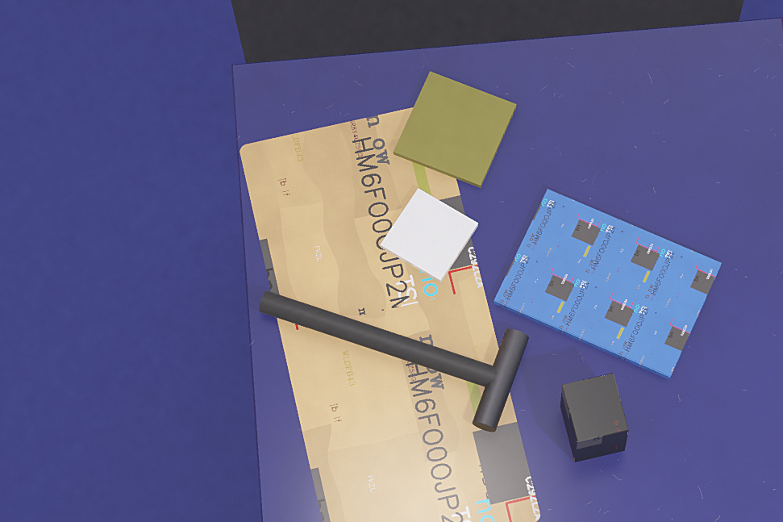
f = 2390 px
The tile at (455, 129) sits 9 feet from the camera.
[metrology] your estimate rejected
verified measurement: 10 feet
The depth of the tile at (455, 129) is 10 feet.
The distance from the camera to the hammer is 10 feet.
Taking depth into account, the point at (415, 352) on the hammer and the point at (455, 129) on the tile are 1 foot apart.
